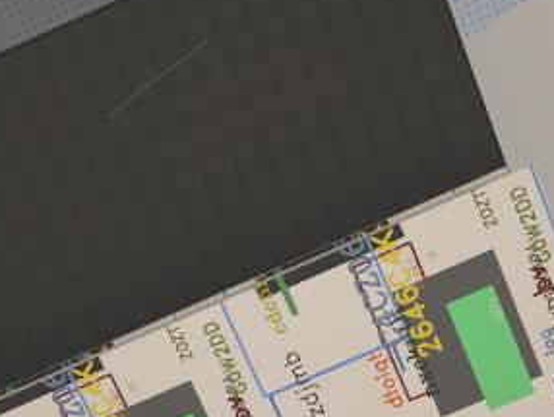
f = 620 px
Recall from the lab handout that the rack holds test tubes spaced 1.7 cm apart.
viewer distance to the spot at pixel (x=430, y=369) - 17 cm
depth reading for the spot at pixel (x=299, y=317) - 16 cm
